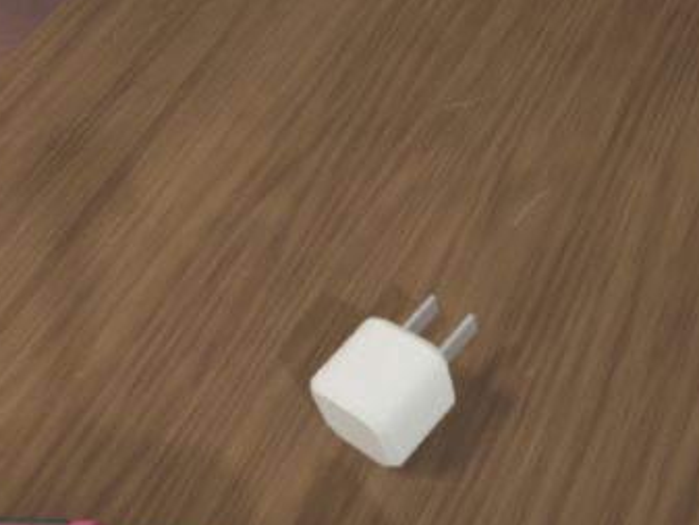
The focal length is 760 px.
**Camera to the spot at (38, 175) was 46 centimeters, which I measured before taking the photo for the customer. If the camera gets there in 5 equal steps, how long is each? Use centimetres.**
That comes to 9.2 cm.

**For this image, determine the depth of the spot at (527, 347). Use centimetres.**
It's 29.5 cm away.

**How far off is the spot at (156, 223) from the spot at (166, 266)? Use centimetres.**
I get 3.6 cm.

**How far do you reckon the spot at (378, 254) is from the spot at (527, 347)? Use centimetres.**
It comes to 8.1 cm.

